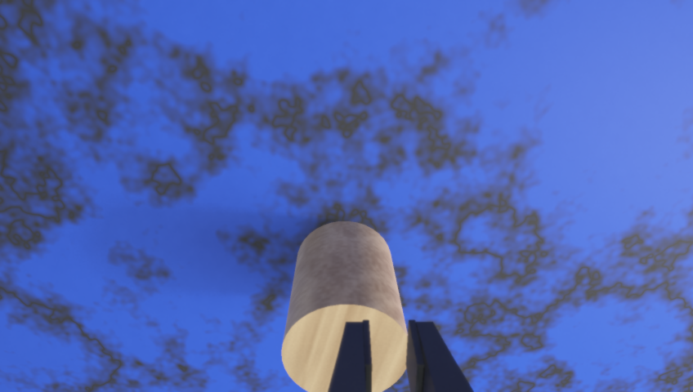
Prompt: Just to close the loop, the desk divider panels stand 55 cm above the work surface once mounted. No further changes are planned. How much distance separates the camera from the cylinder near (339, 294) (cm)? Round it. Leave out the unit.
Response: 15

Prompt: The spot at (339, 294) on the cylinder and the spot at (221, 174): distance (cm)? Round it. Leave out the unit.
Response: 8

